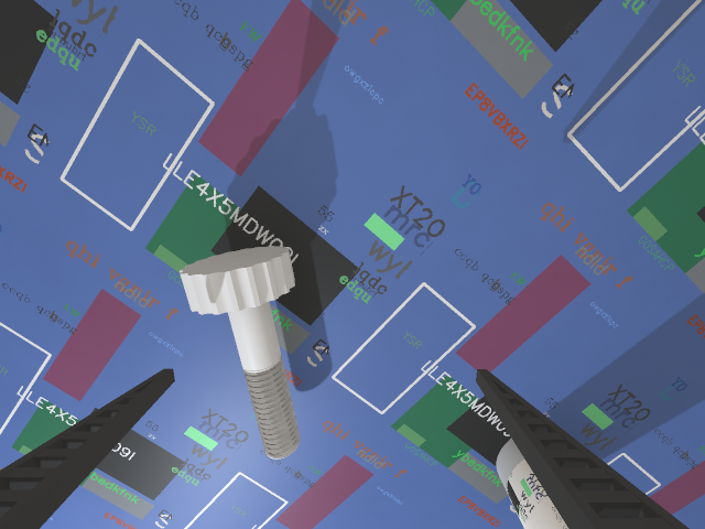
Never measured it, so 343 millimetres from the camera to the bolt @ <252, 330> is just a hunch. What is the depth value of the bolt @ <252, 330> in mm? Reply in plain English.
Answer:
The camera is 138 millimetres from the bolt @ <252, 330>.
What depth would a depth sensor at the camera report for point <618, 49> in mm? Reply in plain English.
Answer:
Roughly 135 millimetres from the viewpoint.
